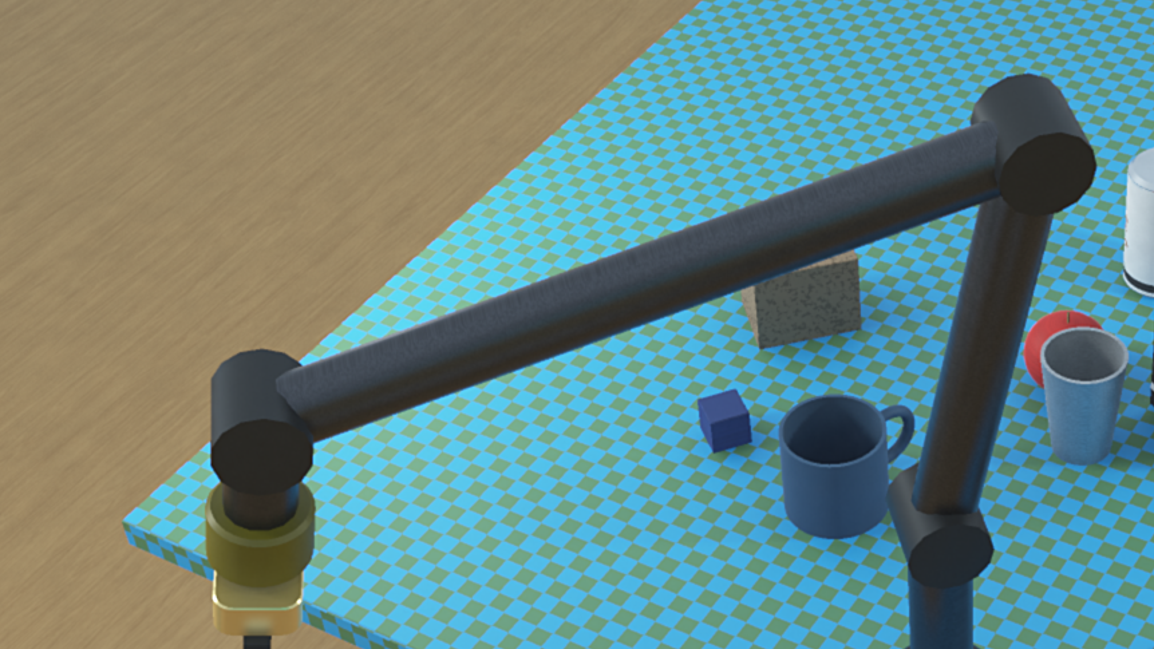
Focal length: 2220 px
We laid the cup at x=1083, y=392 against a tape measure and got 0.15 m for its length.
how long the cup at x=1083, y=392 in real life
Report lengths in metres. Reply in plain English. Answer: It's 0.15 m long.
